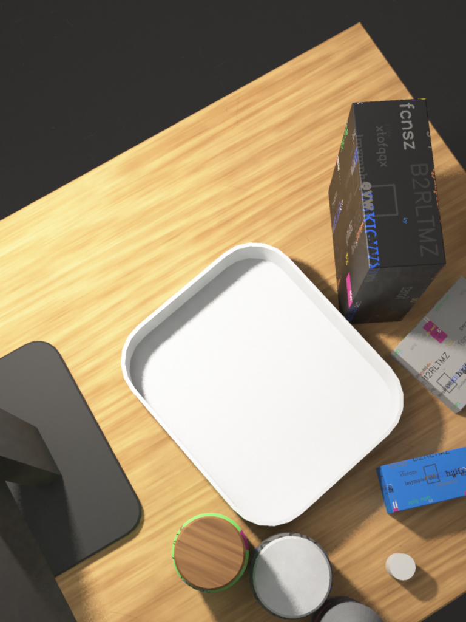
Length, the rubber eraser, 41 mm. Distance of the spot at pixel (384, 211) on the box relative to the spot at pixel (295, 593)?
339 mm.
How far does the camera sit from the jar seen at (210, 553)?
757 mm.
